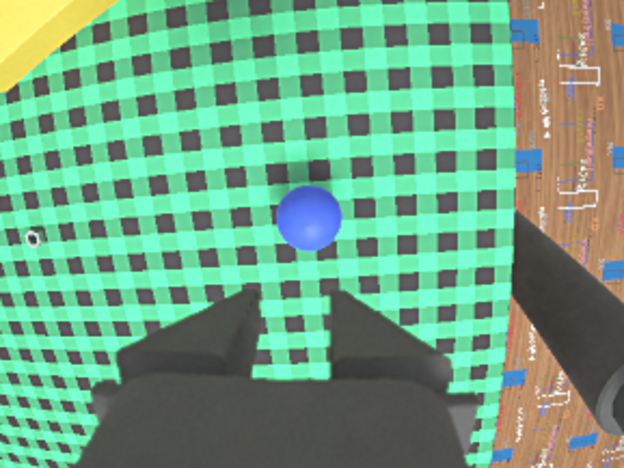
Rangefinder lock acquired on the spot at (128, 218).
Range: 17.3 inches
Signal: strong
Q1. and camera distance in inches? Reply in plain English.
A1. Along the camera's viewing axis, the spot at (128, 218) is 17.3 inches out.

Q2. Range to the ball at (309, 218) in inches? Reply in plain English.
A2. The camera is separated from the ball at (309, 218) by 14.7 inches.

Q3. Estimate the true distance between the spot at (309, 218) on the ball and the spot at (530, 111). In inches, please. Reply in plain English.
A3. As the crow flies, the spot at (309, 218) on the ball to the spot at (530, 111) is 49.9 inches.

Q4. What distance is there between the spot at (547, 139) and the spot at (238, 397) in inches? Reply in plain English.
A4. Taking depth into account, the spot at (547, 139) and the spot at (238, 397) are 59.9 inches apart.

